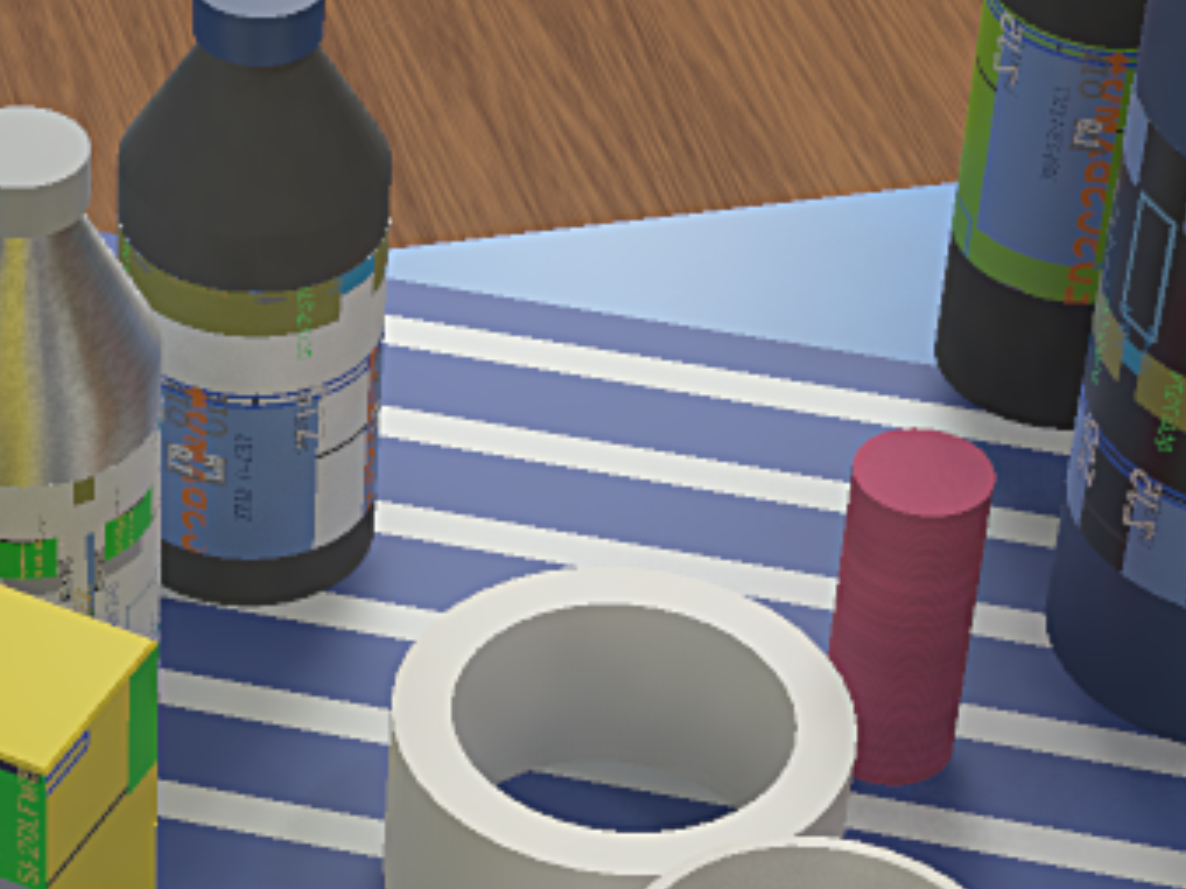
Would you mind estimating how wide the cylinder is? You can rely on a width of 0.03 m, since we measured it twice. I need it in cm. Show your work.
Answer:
Physical span = 3.0 cm (from the question)
There's nothing to calculate: the width is 3.0 cm.
